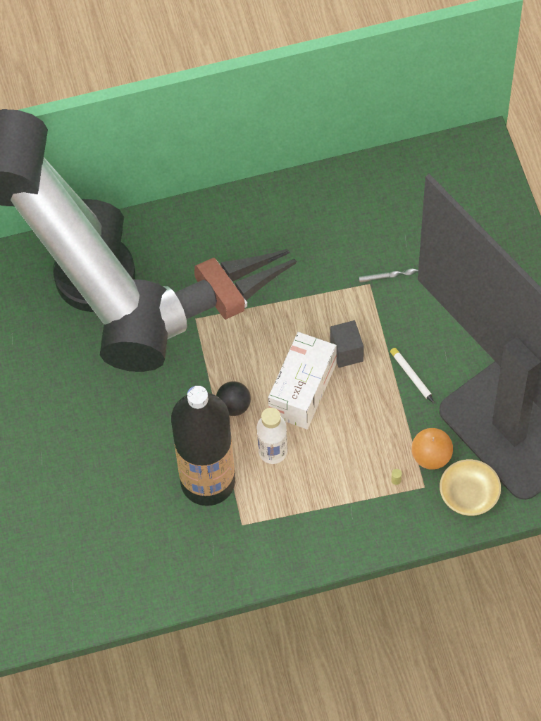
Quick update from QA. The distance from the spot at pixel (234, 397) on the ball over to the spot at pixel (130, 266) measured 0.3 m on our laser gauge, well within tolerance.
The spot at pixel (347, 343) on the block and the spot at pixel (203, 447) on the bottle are 0.4 m apart.
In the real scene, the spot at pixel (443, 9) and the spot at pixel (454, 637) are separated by 1.2 m, point to point.
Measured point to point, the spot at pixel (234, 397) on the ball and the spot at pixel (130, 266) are 0.3 m apart.
